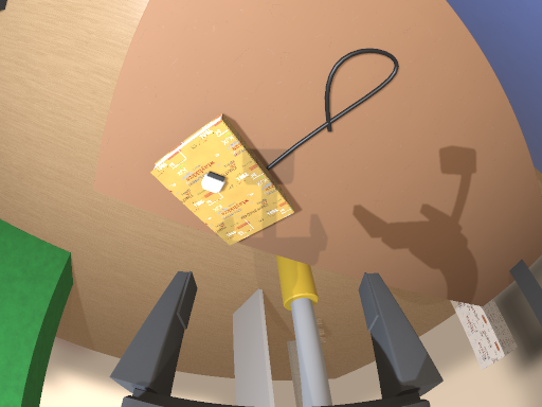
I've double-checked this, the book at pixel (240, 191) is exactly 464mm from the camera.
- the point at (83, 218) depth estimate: 1689mm.
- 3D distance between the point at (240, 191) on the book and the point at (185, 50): 256mm.
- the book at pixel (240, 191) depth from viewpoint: 464mm.
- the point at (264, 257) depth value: 2142mm.
